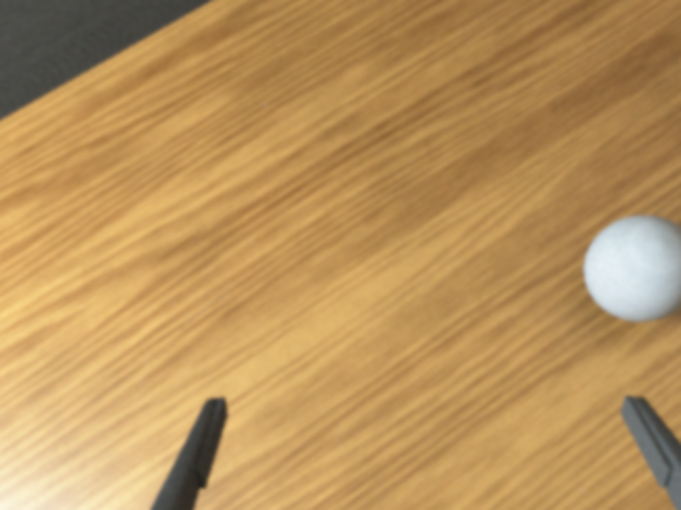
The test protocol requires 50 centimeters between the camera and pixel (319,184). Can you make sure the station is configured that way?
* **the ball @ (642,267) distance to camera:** 28.1 centimeters
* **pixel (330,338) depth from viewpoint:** 34.3 centimeters
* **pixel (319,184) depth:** 39.2 centimeters
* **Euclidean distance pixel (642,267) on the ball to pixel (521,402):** 9.4 centimeters
